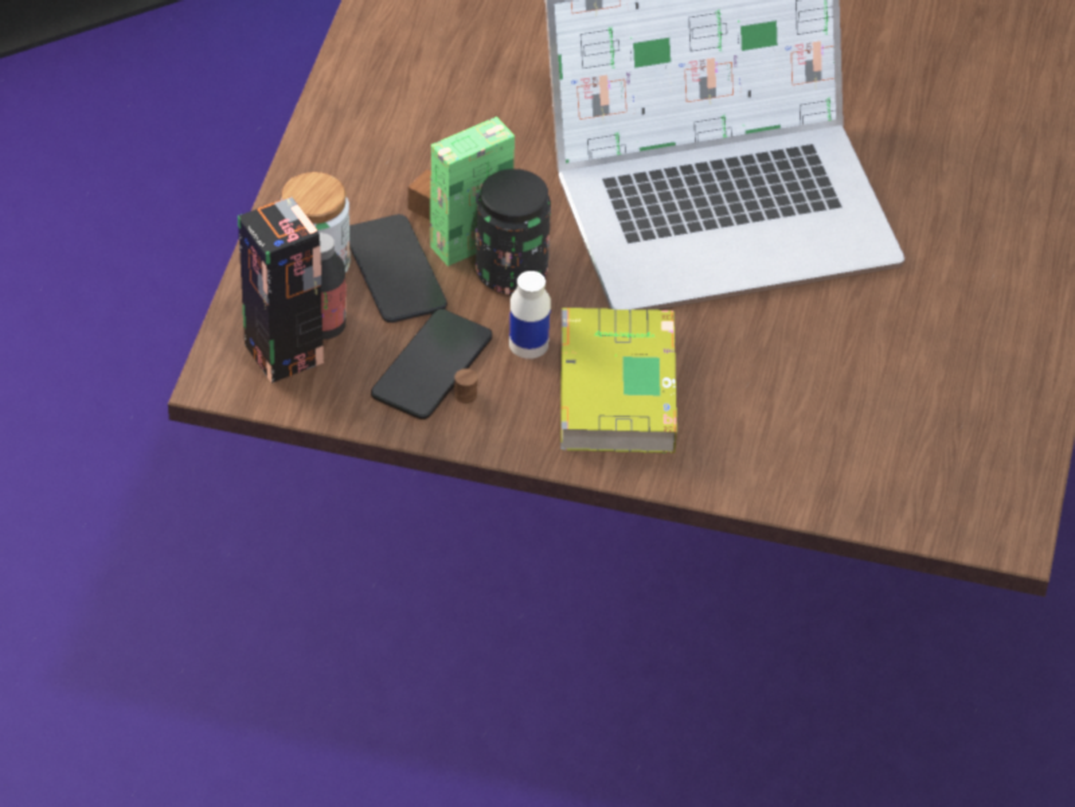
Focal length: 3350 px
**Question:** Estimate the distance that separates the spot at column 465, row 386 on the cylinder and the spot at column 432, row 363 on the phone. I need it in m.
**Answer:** 0.07 meters

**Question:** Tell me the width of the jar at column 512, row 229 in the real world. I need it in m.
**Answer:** 0.08 meters

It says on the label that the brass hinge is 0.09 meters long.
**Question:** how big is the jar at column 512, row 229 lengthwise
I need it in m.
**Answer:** 0.15 meters

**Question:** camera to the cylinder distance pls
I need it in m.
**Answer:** 3.71 meters

